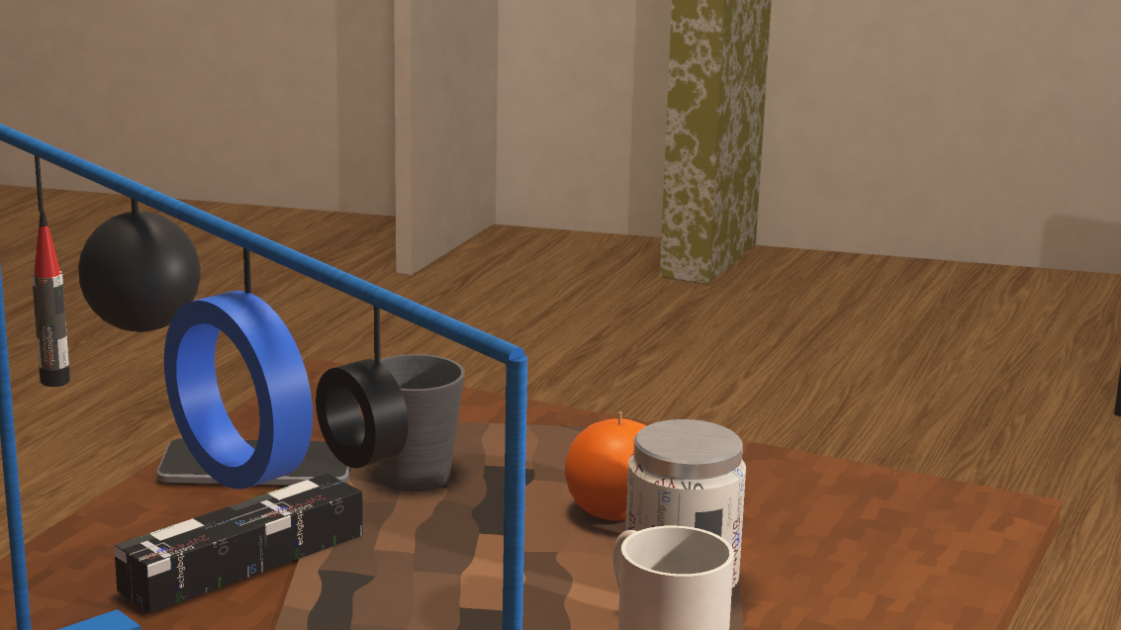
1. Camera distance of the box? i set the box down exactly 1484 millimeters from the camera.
1484 millimeters
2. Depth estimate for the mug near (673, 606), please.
approximately 1349 millimeters
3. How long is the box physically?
approximately 198 millimeters
